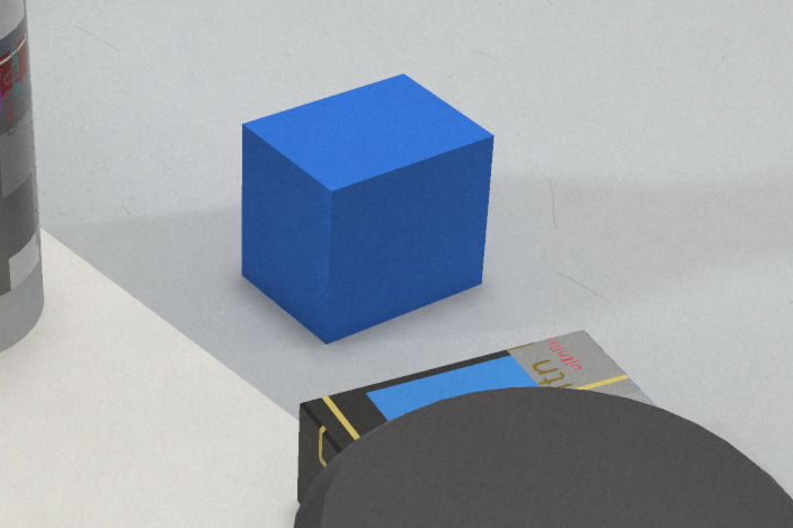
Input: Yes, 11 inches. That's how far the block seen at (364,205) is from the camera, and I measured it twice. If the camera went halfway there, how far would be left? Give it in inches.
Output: It works out to 5.5 inches.
